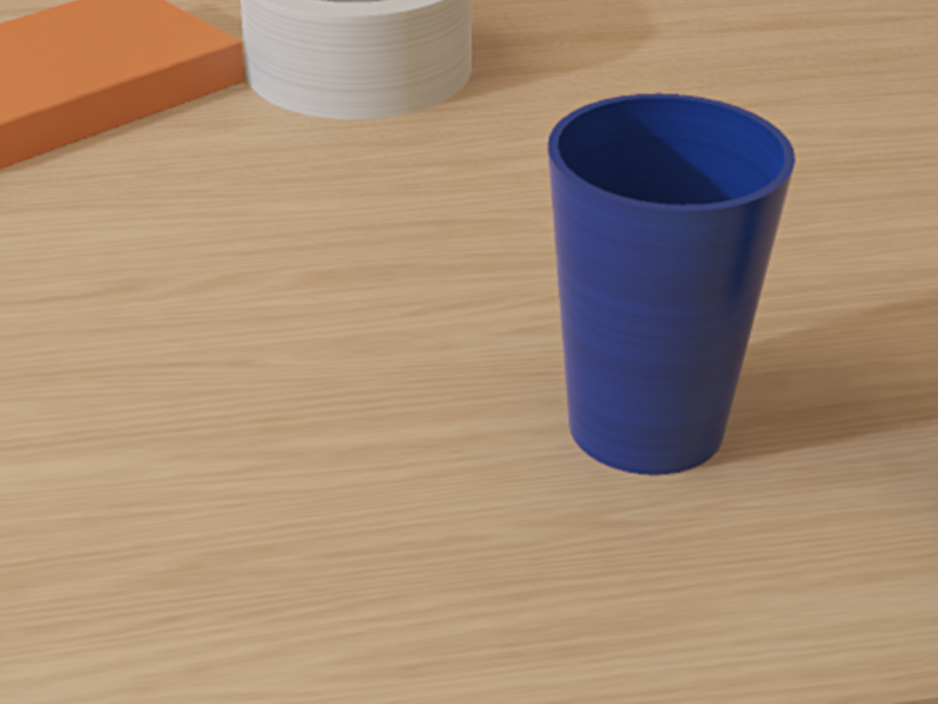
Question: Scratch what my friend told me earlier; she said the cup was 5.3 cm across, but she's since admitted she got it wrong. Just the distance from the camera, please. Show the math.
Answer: Real size ≈ 6.1 cm
Edge pixels: (556, 256), (756, 308)
Size in the image = sqrt((756 - 556)^2 + (308 - 256)^2) = 207 px
Focal length ≈ 1690 px
Depth = focal length * real size / size in the image = 1690 * 6.1 / 207 = 49.8 cm
